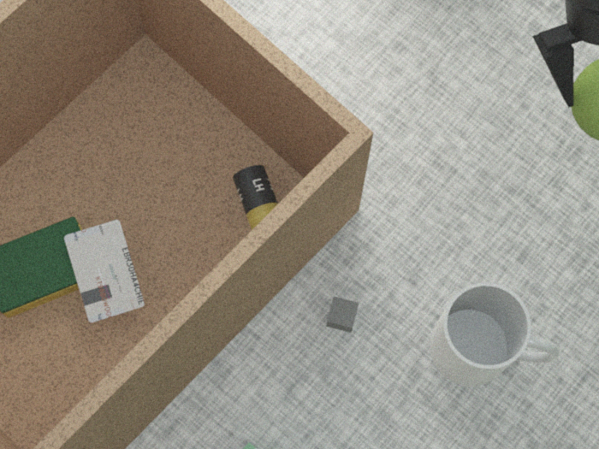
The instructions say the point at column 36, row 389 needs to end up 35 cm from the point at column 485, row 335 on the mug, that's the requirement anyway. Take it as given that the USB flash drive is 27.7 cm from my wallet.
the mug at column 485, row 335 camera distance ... 110.6 cm
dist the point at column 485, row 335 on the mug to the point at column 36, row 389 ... 42.8 cm
